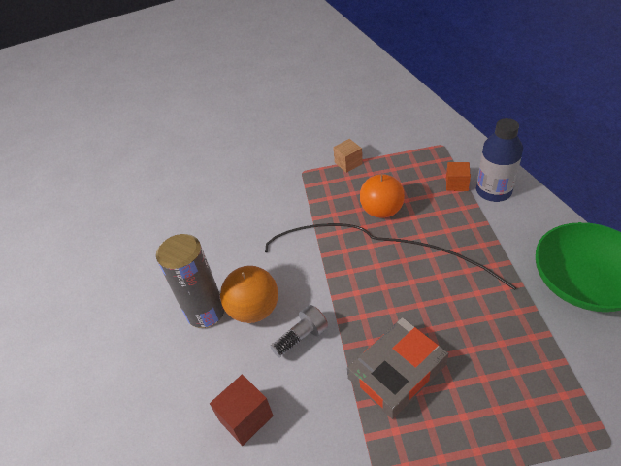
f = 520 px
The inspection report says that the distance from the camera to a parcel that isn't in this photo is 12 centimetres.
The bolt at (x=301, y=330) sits 64 centimetres from the camera.
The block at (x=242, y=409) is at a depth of 55.8 centimetres.
